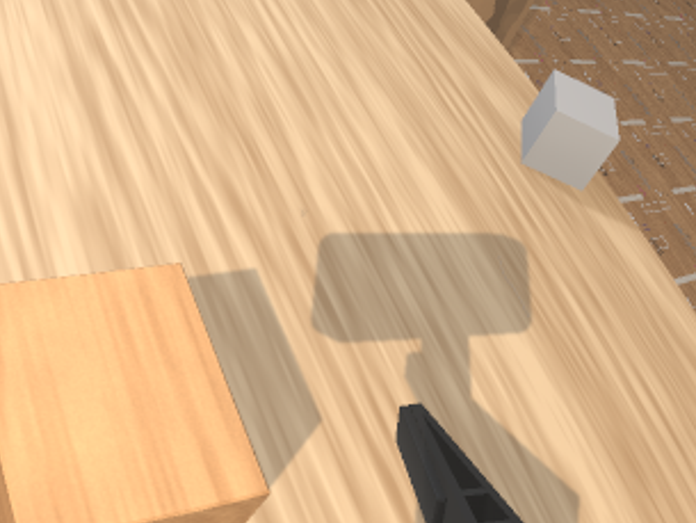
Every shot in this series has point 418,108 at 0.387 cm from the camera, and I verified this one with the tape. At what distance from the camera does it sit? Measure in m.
I think there's been a mix-up: it looks like 0.387 meters, not 0.387 cm.

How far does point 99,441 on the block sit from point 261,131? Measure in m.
0.205 meters

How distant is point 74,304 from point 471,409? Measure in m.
0.162 meters

